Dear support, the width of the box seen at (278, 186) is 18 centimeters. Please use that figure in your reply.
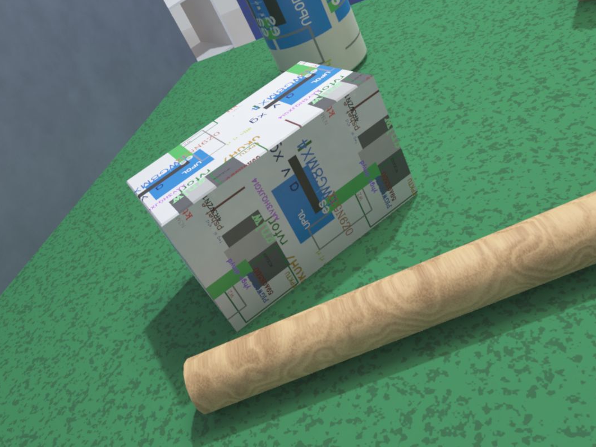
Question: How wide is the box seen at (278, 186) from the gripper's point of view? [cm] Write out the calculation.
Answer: Actual size = 18.0 cm (given)
Answer: 18.0 cm
